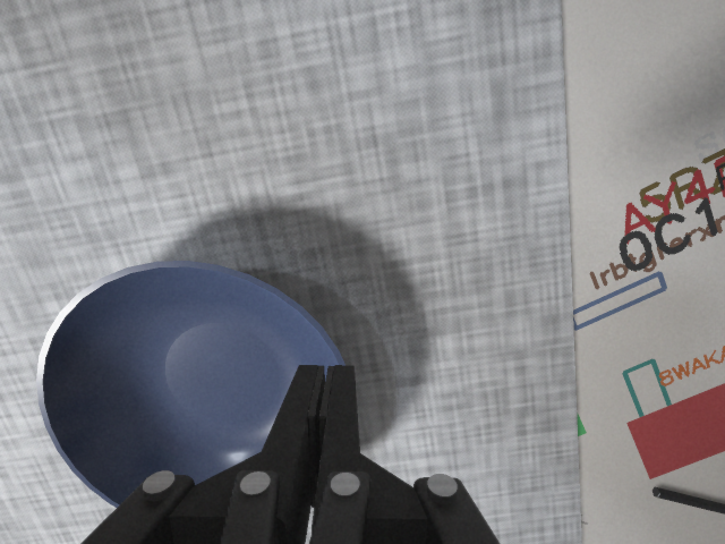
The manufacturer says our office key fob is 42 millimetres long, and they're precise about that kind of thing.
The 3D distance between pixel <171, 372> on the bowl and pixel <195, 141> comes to 134 millimetres.
